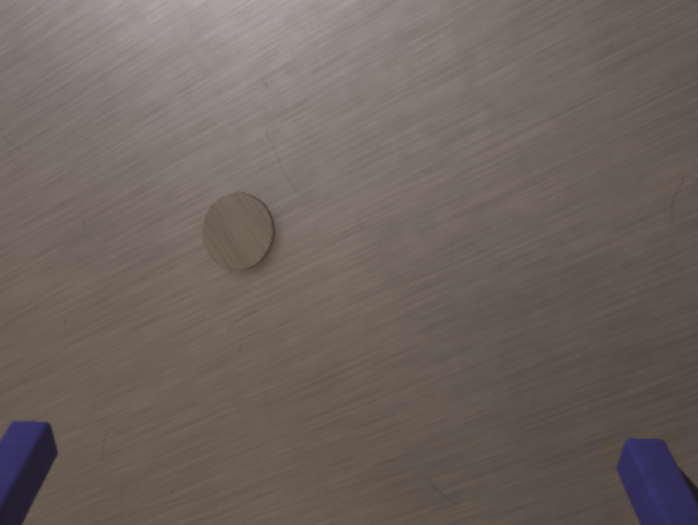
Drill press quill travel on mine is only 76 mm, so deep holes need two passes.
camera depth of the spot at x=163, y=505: 227 mm
